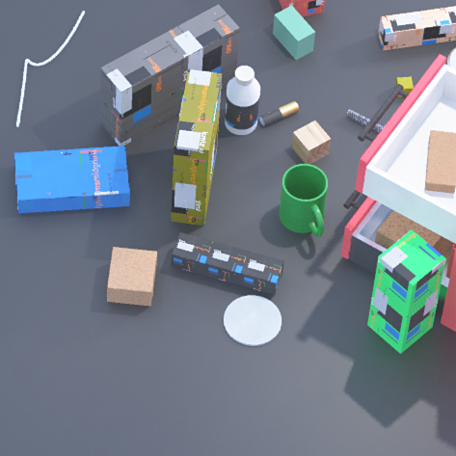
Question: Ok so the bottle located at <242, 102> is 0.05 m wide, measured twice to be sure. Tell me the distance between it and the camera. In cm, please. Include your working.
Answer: Actual size = 5.0 cm (as stated)
Endpoints: (226, 98), (258, 101)
Size in the image = √((258 - 226)² + (101 - 98)²) = 32 px
Focal length ≈ 2700 px
Distance = focal length · actual size / size in the image = 2700 · 5.0 / 32 = 421.9 cm
